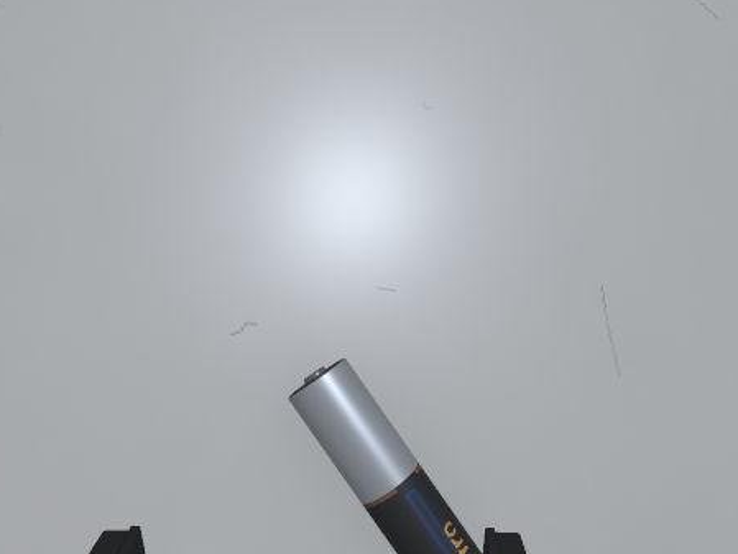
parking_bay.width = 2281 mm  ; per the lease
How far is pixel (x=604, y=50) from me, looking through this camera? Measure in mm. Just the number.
236
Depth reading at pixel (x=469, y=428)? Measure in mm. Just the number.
204
